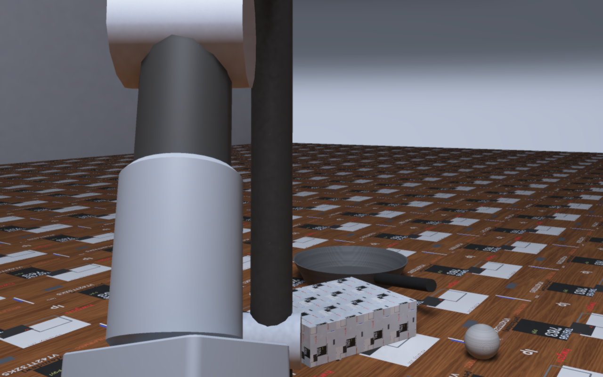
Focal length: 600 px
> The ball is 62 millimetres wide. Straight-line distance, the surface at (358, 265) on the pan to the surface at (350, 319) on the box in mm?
Taking depth into account, the surface at (358, 265) on the pan and the surface at (350, 319) on the box are 635 millimetres apart.
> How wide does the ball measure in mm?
For the ball, the width is 62 millimetres.
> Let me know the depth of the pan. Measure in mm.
The distance from the camera to the pan is 1747 millimetres.
